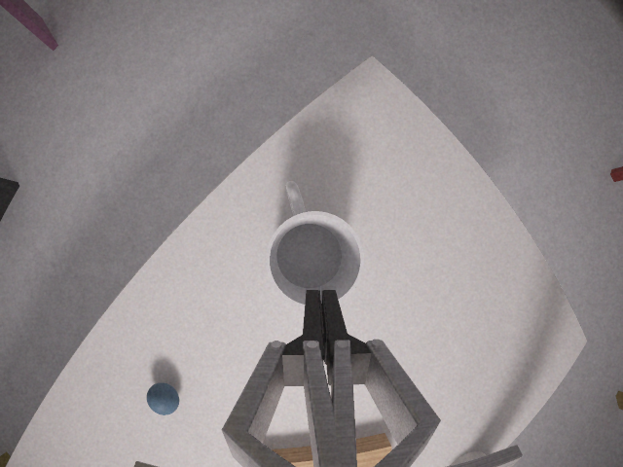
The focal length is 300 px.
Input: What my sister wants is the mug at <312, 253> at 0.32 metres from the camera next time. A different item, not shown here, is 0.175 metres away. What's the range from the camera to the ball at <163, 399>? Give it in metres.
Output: It's about 0.282 metres away.
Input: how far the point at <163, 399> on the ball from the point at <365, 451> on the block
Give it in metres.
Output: 0.256 metres
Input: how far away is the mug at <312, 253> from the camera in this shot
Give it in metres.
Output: 0.333 metres from the camera.
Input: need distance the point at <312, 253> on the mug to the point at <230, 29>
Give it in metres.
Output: Roughly 1.349 metres in a straight line.
